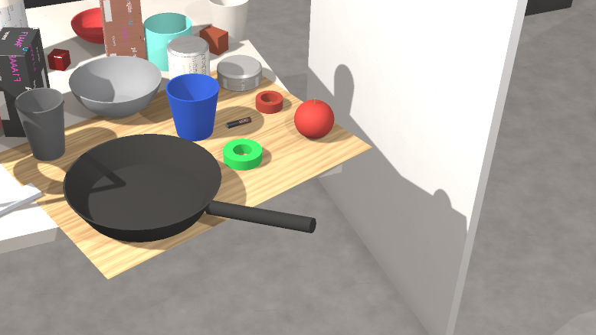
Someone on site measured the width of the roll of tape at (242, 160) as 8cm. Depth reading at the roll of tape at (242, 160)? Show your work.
Physical span ≈ 8.0 cm (as stated)
Edges: (223, 154), (261, 154)
Span in the image = 261 − 223 = 38 px
Focal length ≈ 820 px
Depth = focal length × physical span / span in the image = 820 × 8.0 / 38 = 172.6 cm
